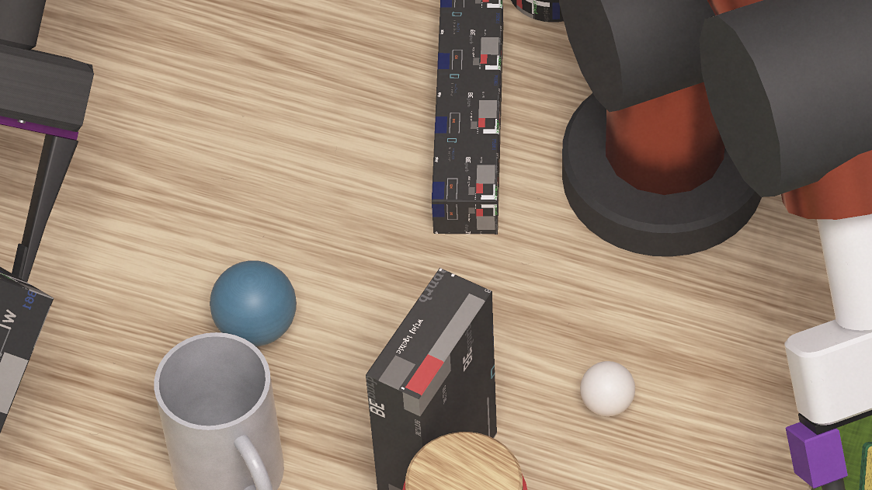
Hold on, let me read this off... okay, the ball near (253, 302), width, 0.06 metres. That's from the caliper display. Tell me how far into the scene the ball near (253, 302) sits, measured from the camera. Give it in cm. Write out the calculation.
True size ≈ 6.0 cm (your figure)
Endpoints: (213, 285), (292, 317)
Size in the image = sqrt((292 - 213)^2 + (317 - 285)^2) = 85 px
Focal length ≈ 2820 px
Depth = focal length * true size / size in the image = 2820 * 6.0 / 85 = 199.1 cm
